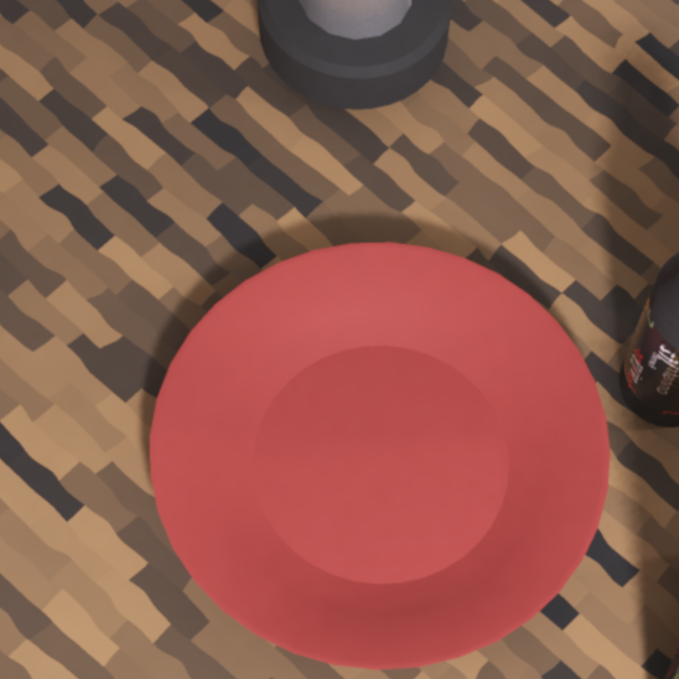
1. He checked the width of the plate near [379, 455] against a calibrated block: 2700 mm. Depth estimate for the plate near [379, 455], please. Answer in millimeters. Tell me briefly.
Looks like 759 mm.
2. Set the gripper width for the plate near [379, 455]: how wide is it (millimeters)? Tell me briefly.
Roughly 203 mm. The 2700 mm figure must have the wrong number or unit.
